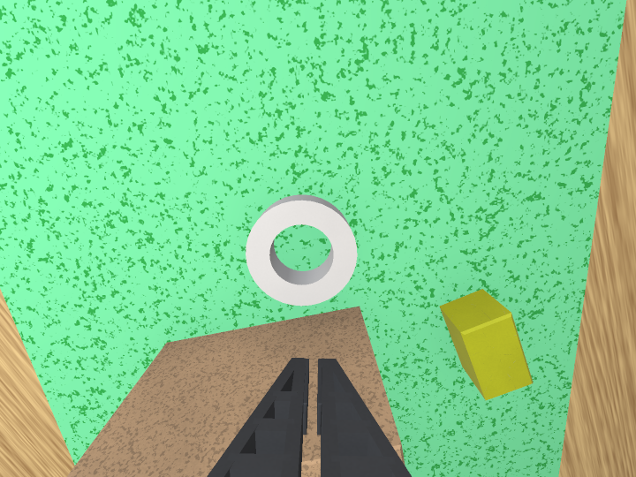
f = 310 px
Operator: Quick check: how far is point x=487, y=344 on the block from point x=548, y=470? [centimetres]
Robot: 15.3 centimeters
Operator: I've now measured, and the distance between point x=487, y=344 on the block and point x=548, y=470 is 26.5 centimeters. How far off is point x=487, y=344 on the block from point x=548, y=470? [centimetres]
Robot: 26.5 centimeters
